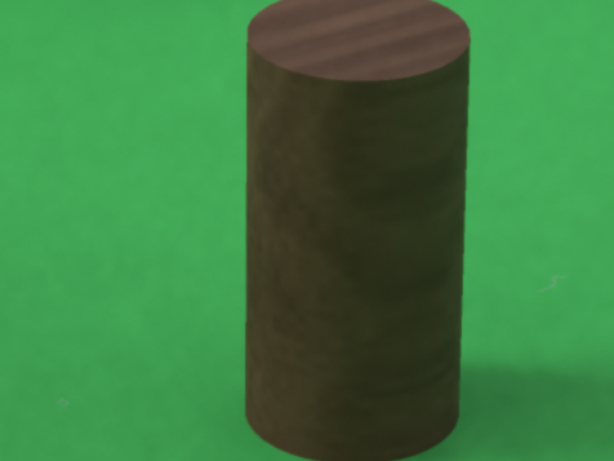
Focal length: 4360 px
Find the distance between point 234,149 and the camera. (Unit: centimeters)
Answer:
70.2 centimeters.
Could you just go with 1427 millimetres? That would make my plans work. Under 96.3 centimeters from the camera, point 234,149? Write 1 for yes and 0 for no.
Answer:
1
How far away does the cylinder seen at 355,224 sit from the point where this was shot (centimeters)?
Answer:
59.5 centimeters.
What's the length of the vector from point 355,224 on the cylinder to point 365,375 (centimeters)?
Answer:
2.4 centimeters.
